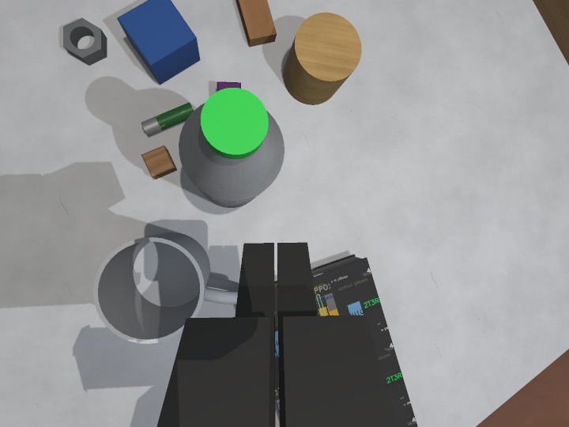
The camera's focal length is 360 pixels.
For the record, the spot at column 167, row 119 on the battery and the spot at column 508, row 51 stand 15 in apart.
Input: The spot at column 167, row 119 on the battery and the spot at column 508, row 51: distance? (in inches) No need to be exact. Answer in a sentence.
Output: Measured point to point, the spot at column 167, row 119 on the battery and the spot at column 508, row 51 are 15 in apart.
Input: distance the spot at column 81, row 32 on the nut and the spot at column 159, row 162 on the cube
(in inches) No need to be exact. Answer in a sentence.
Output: The segment joining the spot at column 81, row 32 on the nut and the spot at column 159, row 162 on the cube has a length of 5 in.
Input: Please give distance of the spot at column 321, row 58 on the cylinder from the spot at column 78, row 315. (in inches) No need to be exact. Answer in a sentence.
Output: The spot at column 321, row 58 on the cylinder and the spot at column 78, row 315 are 12 in apart.
